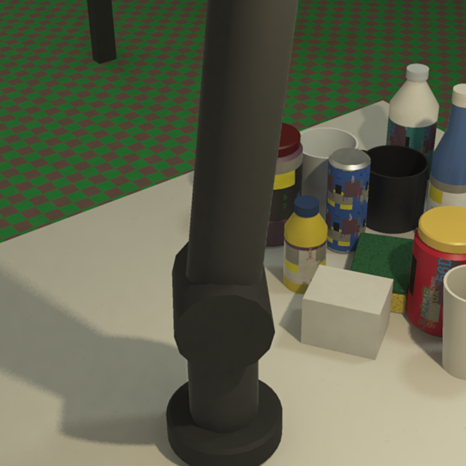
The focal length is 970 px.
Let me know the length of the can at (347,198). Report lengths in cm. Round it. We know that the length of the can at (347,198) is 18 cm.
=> 18
